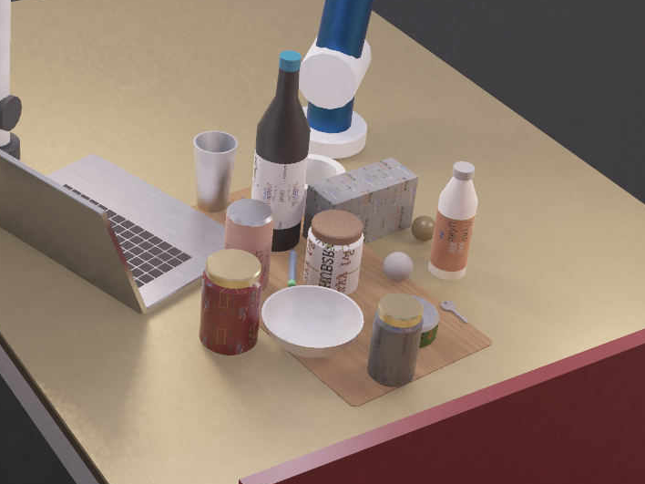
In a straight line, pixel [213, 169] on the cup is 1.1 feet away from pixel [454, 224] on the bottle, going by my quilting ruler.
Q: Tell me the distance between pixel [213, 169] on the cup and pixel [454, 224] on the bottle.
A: 1.1 feet
